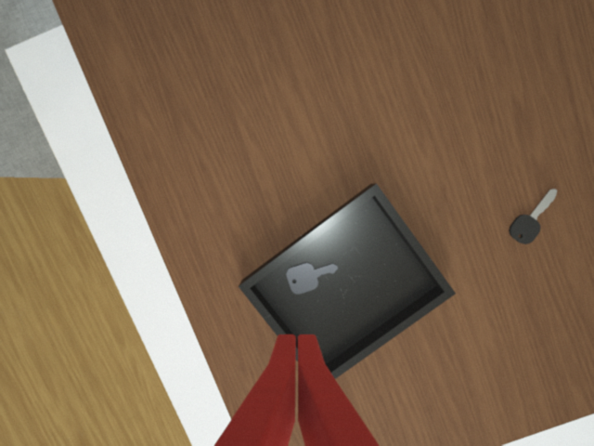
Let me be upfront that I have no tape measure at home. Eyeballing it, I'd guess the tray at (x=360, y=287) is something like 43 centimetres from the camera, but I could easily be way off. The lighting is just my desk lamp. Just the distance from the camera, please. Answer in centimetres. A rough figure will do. 34
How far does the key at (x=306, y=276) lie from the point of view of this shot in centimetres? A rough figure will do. 33
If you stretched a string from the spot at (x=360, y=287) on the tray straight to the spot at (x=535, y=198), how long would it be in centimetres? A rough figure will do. 18
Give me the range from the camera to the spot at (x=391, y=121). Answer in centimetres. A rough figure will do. 33
